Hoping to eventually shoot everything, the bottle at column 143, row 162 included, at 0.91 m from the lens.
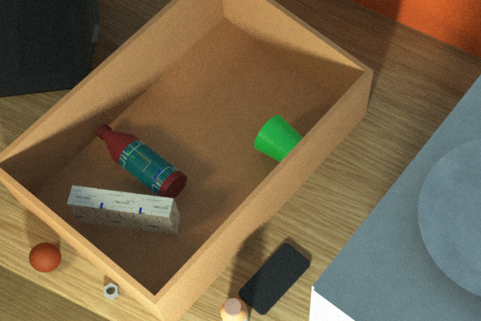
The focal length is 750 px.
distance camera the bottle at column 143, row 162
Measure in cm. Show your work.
True span ≈ 6.2 cm
Endpoints: (129, 172), (149, 147)
Span in pixels = √((149 − 129)² + (172 − 147)²) = 32 px
Distance from the camera = focal length × true span / span in pixels = 750 × 6.2 / 32 = 145.3 cm
